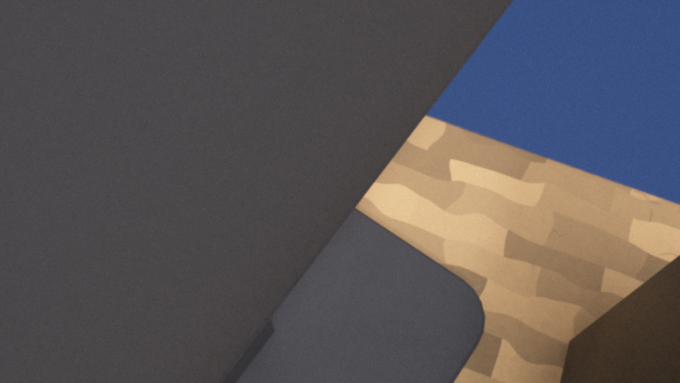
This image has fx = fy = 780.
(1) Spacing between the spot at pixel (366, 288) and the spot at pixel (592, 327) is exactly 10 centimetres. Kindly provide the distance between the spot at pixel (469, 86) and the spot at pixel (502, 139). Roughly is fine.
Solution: The 3D distance between the spot at pixel (469, 86) and the spot at pixel (502, 139) comes to 9 centimetres.
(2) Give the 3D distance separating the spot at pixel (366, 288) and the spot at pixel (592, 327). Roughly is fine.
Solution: The Euclidean distance from the spot at pixel (366, 288) to the spot at pixel (592, 327) measures 10 centimetres.
